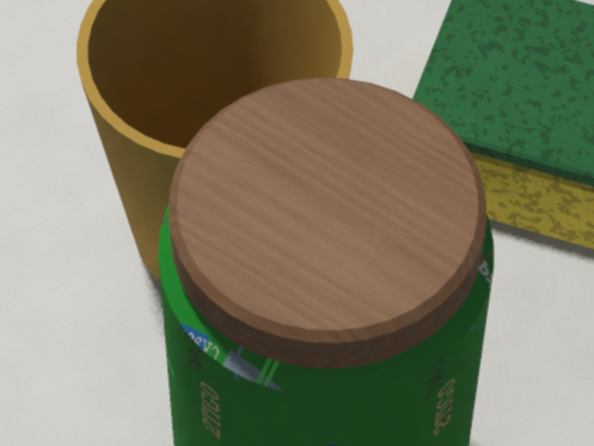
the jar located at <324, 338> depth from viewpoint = 51 cm
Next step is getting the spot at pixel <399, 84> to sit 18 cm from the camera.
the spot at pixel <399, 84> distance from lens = 72 cm
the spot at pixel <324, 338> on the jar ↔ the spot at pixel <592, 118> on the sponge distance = 18 cm
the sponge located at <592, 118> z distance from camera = 66 cm
